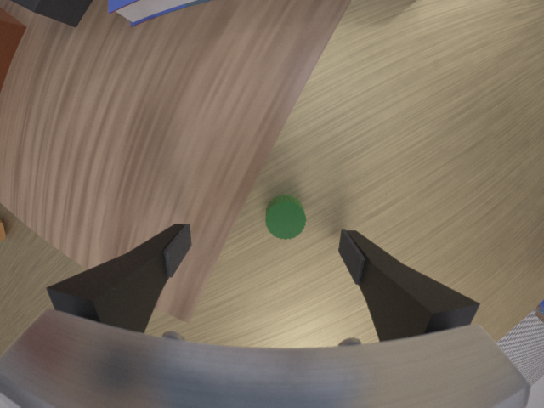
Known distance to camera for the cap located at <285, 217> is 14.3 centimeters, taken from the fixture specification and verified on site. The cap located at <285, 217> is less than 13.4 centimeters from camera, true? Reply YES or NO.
NO

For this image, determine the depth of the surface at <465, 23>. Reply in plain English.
The camera is 11.5 centimeters from the surface at <465, 23>.

